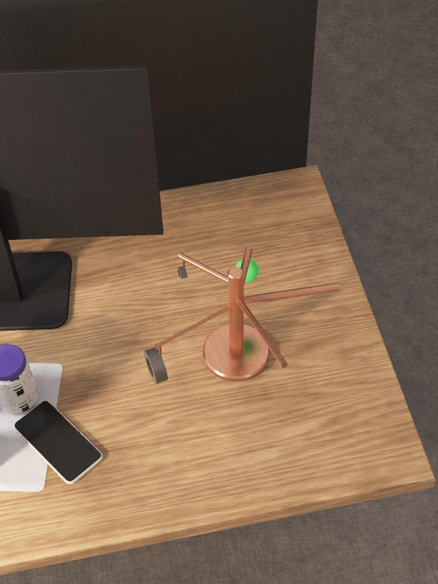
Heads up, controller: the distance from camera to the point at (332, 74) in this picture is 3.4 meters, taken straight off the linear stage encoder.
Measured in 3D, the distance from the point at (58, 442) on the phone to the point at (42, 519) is 0.13 meters.
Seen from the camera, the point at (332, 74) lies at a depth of 3.4 meters.
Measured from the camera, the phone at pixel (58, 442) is 1.6 meters away.
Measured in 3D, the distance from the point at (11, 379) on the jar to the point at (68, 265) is 0.32 meters.
